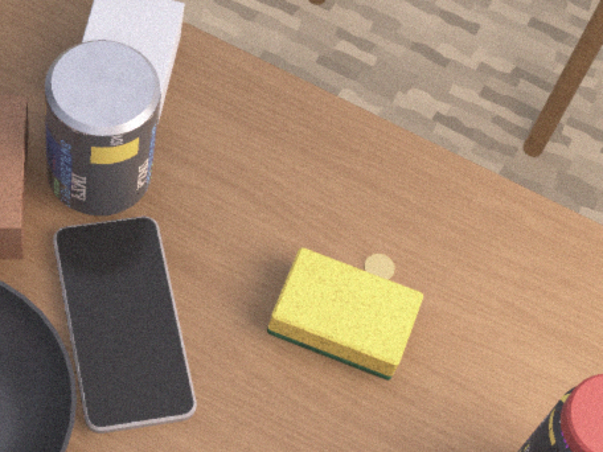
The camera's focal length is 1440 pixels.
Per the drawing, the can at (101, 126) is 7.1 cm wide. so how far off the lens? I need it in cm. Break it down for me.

Actual span ≈ 7.1 cm (your figure)
Endpoints: (45, 128), (155, 128)
Span in the image = 155 − 45 = 110 px
Depth = focal length × actual span / span in the image = 1440 × 7.1 / 110 = 92.9 cm
